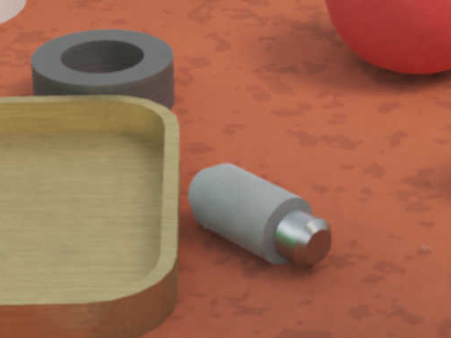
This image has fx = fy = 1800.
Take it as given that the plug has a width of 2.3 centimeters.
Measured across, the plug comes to 2.3 centimeters.
